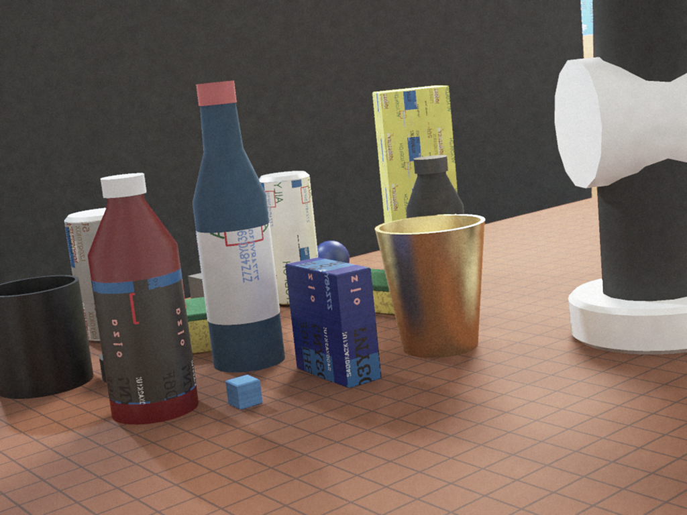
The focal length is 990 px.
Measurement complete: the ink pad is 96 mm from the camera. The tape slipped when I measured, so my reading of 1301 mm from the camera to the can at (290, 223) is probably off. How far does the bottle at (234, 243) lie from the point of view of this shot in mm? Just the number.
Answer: 777
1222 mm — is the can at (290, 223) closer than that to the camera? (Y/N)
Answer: Y
